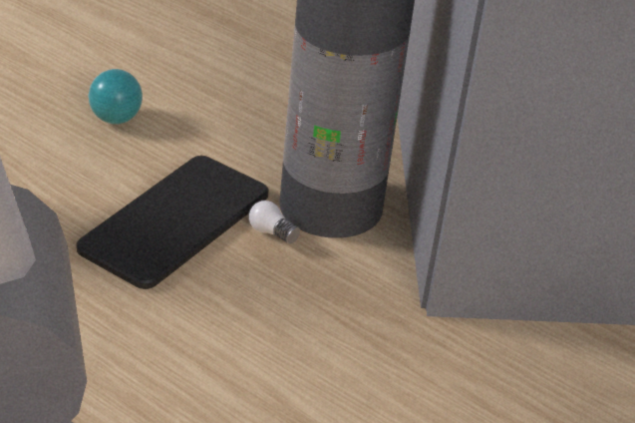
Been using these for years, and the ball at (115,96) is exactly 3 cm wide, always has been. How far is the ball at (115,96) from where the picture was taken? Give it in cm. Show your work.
Physical span = 3.0 cm (given)
Opposite edges: (89, 96), (142, 96)
Span in pixels = 142 - 89 = 53 px
Focal length ~ 1380 px
Distance = focal length * physical span / span in pixels = 1380 * 3.0 / 53 = 78.1 cm
